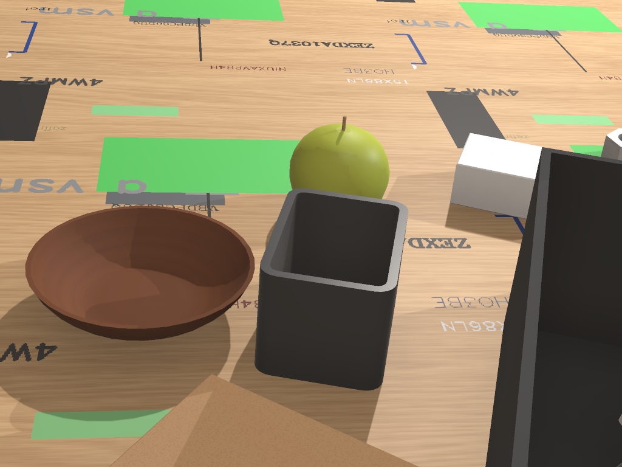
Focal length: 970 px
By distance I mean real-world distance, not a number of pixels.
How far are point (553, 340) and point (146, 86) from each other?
45.7cm

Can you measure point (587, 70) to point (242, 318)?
56.8cm

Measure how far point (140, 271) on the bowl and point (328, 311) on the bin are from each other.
15.4cm

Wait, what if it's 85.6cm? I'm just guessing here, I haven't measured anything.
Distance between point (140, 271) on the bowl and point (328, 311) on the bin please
15.4cm

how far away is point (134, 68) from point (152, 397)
46.8cm

